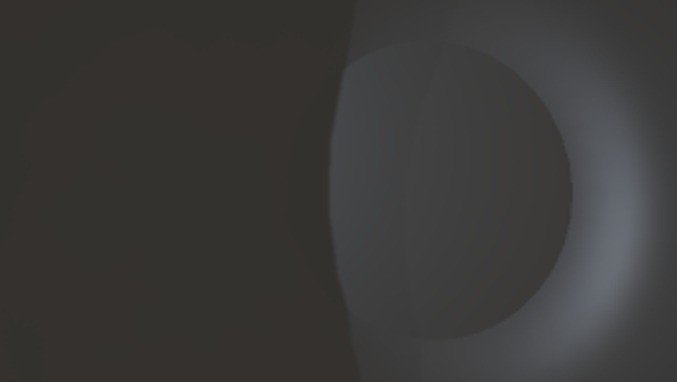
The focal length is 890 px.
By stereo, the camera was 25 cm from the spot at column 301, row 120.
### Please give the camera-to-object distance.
25 cm

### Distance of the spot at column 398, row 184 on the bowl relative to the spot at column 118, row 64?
Approx. 7.9 cm

